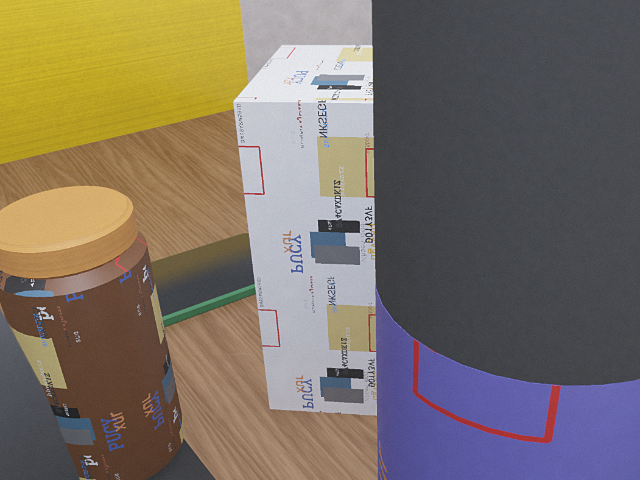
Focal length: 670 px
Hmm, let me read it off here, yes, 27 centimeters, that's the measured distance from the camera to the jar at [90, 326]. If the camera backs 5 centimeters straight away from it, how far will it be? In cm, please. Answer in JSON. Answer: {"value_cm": 32}
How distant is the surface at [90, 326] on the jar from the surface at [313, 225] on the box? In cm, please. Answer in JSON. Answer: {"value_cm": 10}
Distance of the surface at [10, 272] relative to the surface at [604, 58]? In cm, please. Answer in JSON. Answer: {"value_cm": 23}
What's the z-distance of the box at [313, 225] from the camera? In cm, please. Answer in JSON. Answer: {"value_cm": 30}
